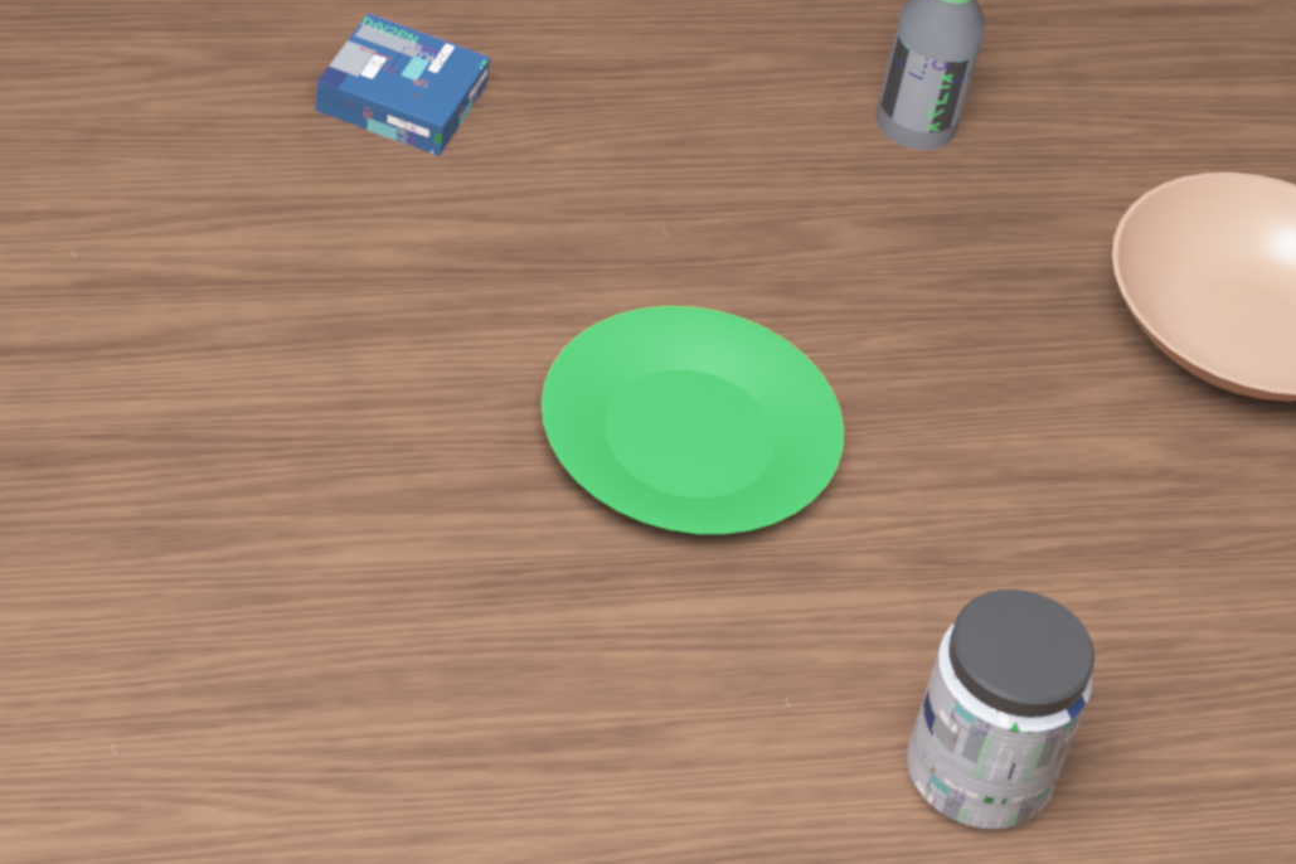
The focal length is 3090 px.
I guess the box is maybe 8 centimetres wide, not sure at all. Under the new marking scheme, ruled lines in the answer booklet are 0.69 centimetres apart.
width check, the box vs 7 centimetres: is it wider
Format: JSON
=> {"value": true}
